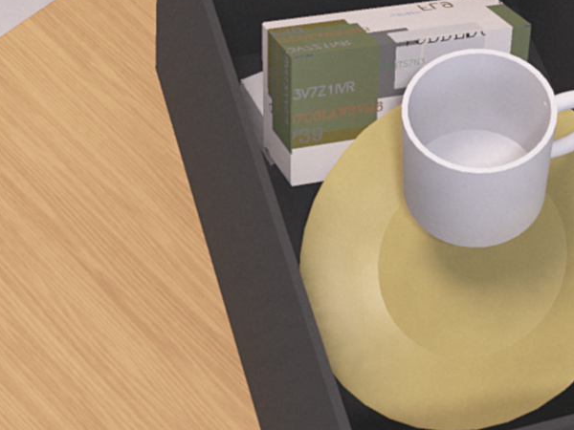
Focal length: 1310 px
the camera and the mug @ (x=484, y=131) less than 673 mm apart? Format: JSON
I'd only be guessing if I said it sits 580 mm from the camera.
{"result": false}
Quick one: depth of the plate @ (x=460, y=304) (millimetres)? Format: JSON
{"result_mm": 822}
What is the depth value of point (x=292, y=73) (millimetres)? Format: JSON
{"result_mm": 830}
